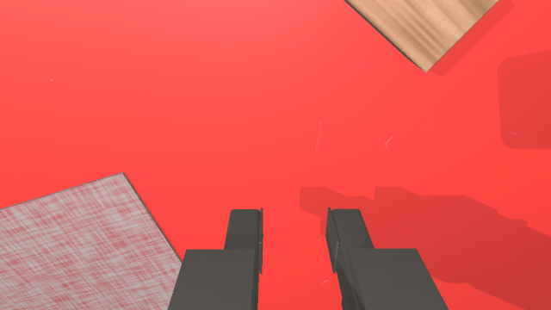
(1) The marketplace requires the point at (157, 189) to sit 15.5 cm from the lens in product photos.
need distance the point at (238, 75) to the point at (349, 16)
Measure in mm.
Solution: Approx. 55 mm.
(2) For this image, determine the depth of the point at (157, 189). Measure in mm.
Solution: Approx. 190 mm.
